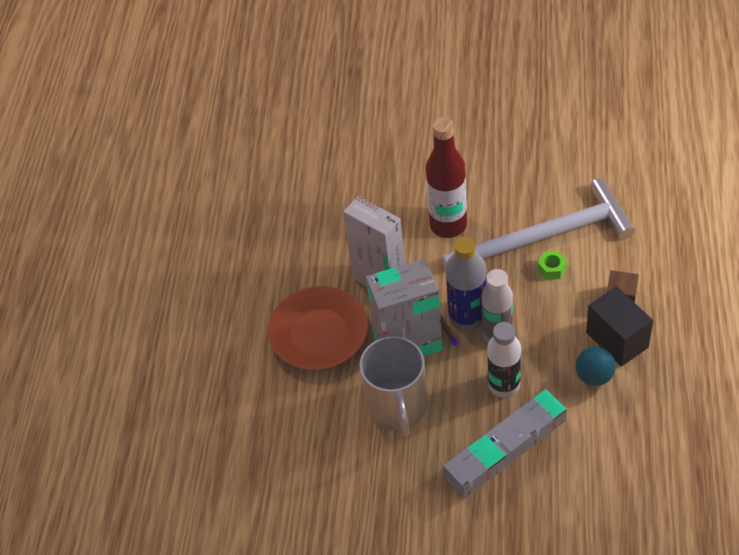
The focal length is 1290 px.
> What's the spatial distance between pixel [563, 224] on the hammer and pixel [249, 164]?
Estimated: 1.8 feet.
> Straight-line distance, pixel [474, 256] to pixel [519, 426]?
0.8 feet or so.
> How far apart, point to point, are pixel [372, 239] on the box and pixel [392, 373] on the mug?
Around 0.6 feet, point to point.
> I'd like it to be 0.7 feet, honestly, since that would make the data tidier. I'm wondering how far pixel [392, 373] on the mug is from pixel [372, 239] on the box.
0.6 feet or so.
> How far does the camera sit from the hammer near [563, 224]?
Roughly 6.6 feet from the viewpoint.
